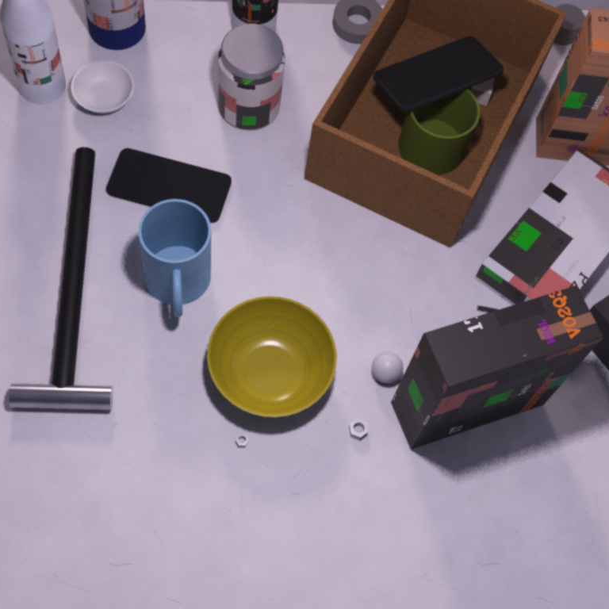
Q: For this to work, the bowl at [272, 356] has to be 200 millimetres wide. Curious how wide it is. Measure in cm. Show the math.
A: Depth ≈ 114.8 cm
Opposite edges: (207, 356), (336, 356)
Span in pixels = 336 - 207 = 129 px
Focal length ≈ 1040 px
Actual span = depth * span in pixels / focal length = 114.8 * 129 / 1040 = 14.2 cm
